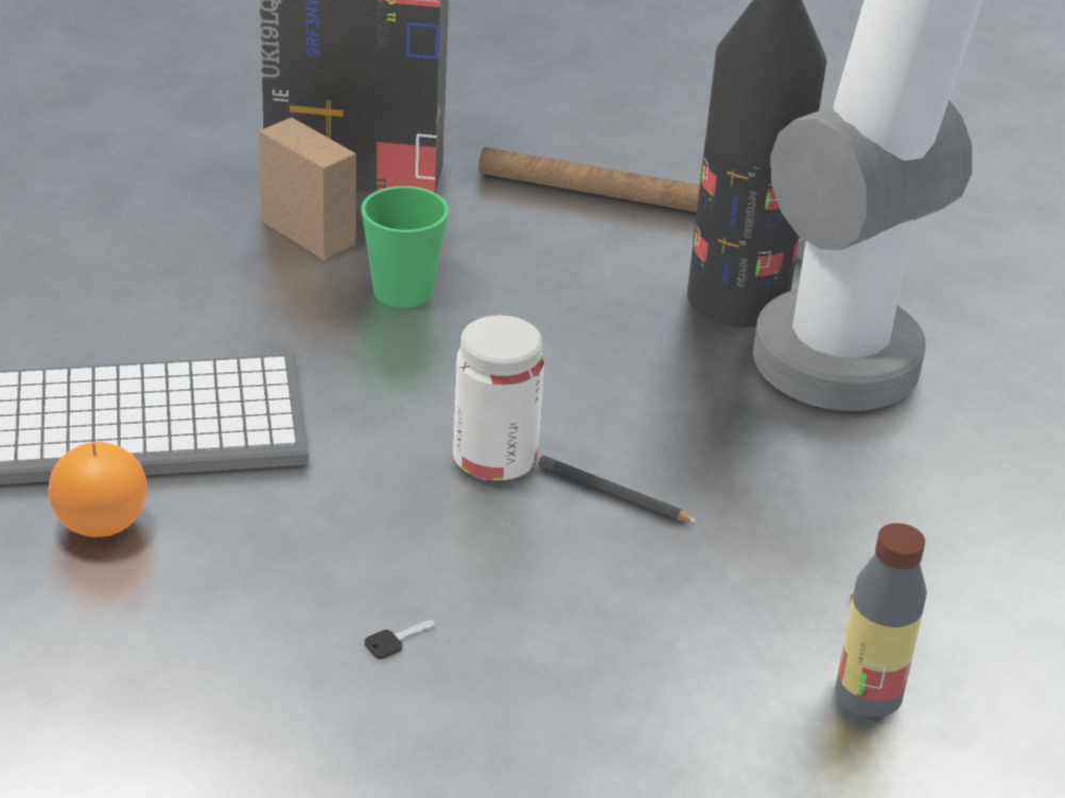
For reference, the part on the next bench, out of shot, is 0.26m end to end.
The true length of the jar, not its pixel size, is 0.12m.
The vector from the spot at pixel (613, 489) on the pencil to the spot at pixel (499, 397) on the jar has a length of 0.12m.
